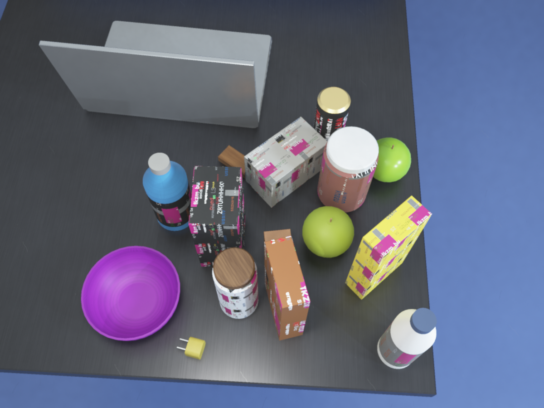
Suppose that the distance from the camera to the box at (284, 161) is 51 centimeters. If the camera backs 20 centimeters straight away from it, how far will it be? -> Going by the figure you gave, it's 71 centimeters.
